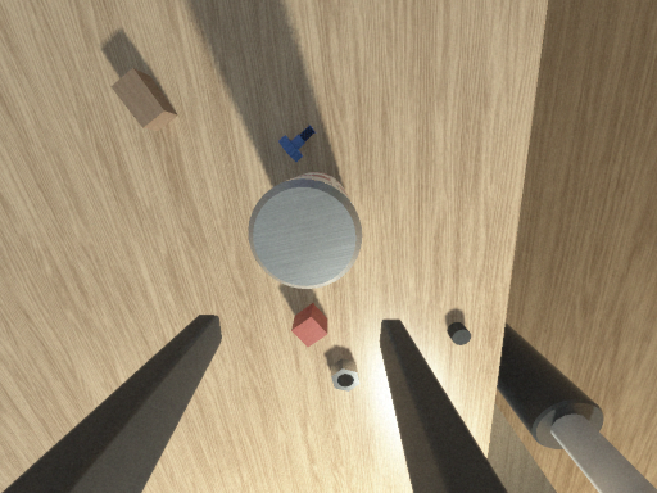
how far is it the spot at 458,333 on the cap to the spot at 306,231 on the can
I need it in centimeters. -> Approx. 24.5 cm.
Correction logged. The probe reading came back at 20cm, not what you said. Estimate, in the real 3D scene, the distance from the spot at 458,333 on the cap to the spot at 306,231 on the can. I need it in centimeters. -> 20 cm.
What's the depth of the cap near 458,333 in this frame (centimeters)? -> Approx. 23.5 cm.
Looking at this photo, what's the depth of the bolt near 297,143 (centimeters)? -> Approx. 18.2 cm.
